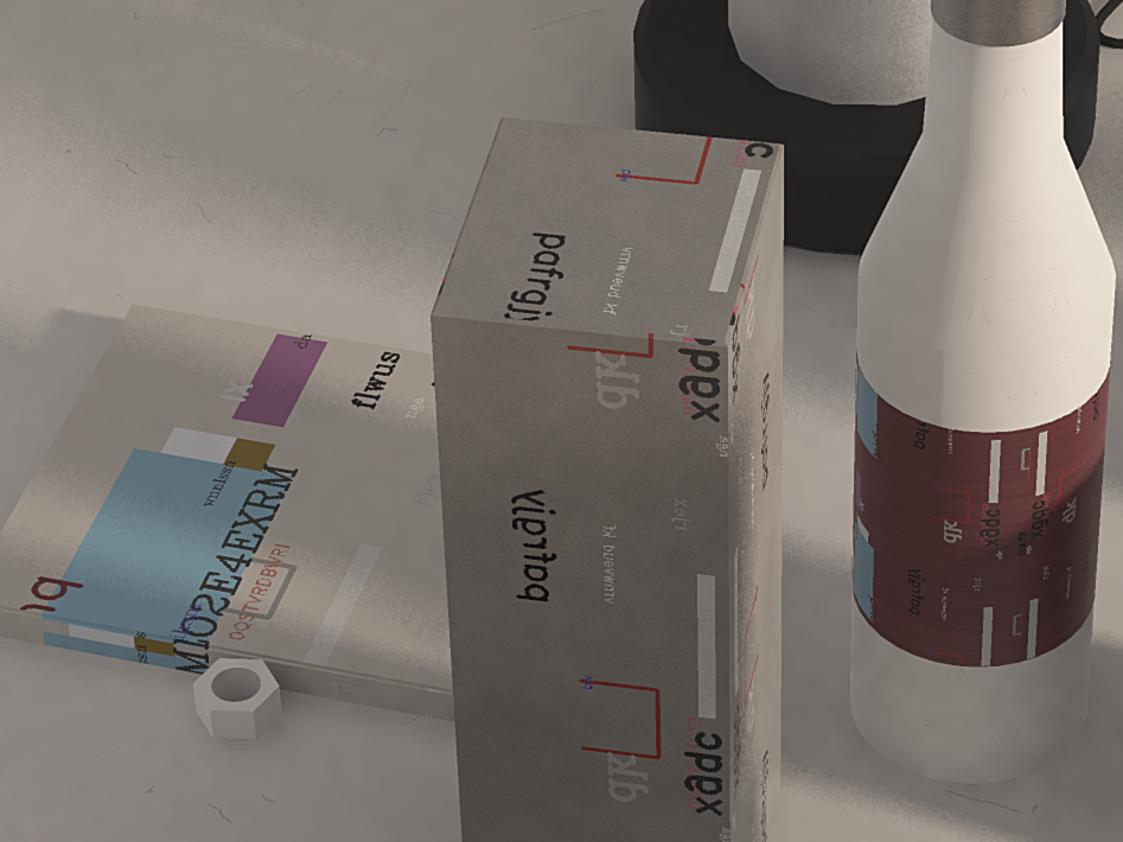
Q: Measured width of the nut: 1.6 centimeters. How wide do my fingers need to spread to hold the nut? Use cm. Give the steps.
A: Physical span = 1.6 cm (as stated)
So the width is 1.6 cm.
